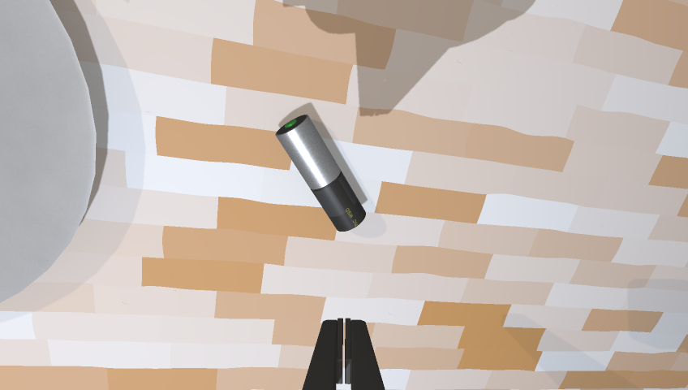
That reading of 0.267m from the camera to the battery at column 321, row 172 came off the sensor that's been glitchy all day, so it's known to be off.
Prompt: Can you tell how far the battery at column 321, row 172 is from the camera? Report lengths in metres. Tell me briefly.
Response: Estimated at 0.223m.

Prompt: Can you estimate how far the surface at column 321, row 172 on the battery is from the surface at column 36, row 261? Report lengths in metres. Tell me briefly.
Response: approx 0.163m

